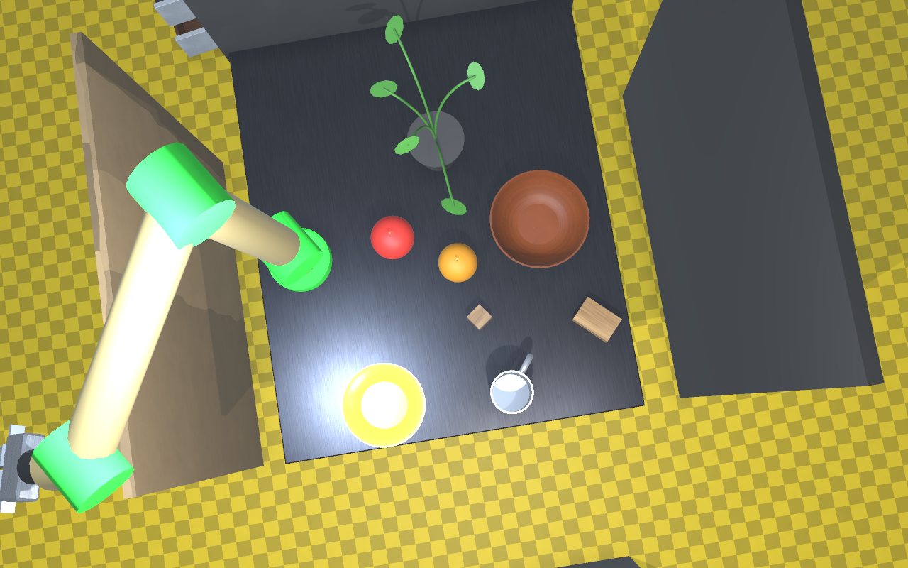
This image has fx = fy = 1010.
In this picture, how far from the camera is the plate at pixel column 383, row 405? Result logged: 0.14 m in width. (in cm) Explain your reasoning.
Physical span ≈ 14.0 cm (given)
Endpoints: (342, 405), (425, 405)
Apparent span = 425 - 342 = 83 px
Distance = focal length · physical span / apparent span = 1010 · 14.0 / 83 = 170.4 cm
